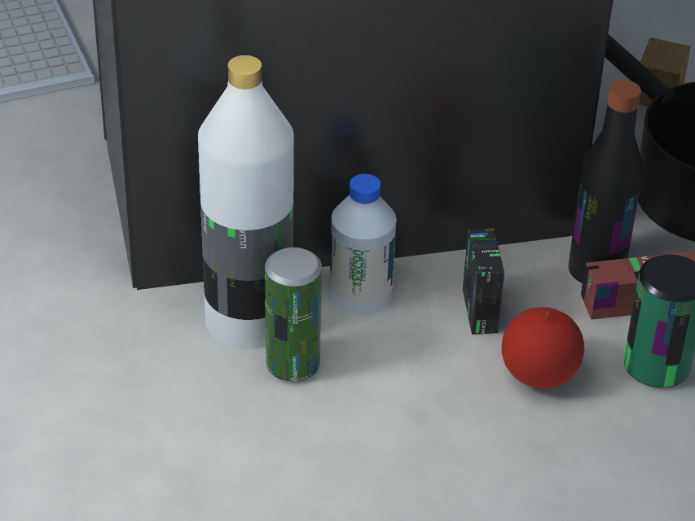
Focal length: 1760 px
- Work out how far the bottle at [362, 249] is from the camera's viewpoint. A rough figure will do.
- ~6 feet.
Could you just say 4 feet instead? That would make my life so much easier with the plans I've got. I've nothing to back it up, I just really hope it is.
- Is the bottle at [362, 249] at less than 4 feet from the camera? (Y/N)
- N.
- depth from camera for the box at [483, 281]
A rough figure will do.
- ~6 feet.
